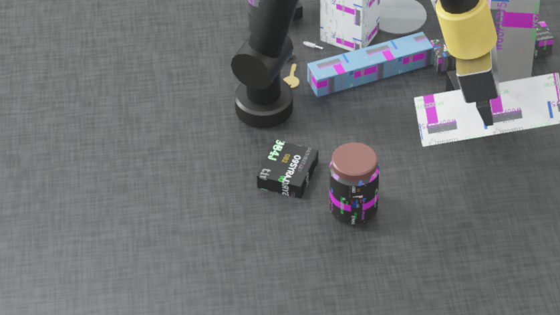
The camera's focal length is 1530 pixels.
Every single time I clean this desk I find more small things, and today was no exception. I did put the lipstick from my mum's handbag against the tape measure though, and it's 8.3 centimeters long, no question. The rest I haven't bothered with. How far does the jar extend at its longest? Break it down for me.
Distance from the camera ~ 219.2 cm
Opposite edges: (354, 142), (354, 223)
Size in pixels = 223 - 142 = 81 px
Physical size = distance from the camera * size in pixels / focal length = 219.2 * 81 / 1530 = 11.6 cm
